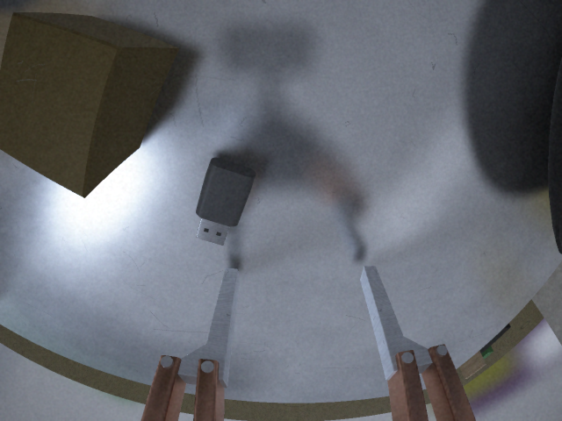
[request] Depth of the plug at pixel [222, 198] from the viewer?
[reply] roughly 3.8 inches
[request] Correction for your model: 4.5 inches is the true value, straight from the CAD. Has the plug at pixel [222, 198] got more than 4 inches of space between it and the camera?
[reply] yes
